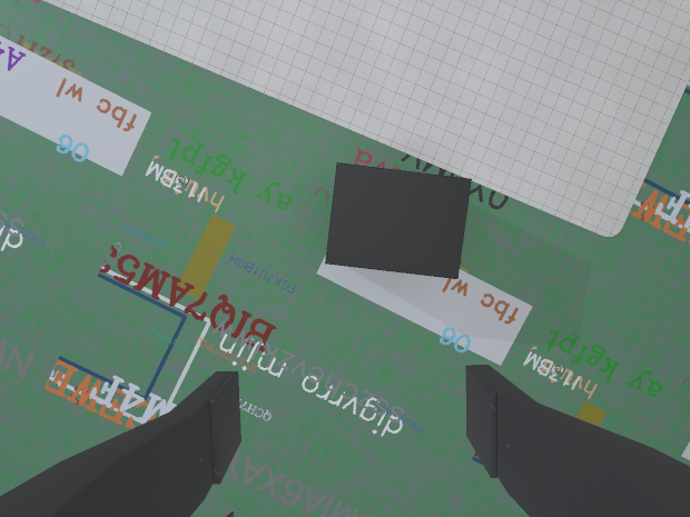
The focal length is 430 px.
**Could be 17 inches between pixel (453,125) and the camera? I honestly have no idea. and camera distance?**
9.9 inches

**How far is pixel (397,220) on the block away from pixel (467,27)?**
5.2 inches

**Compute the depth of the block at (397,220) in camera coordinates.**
7.9 inches

